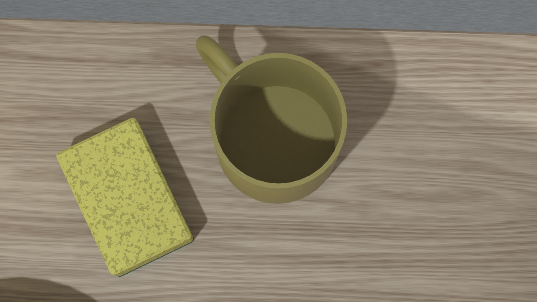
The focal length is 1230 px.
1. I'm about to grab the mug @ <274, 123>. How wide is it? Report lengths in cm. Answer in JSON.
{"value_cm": 8}
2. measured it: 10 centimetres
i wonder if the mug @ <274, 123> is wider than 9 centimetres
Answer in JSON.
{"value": true}
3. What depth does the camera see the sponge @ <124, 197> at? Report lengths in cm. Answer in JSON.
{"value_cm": 96}
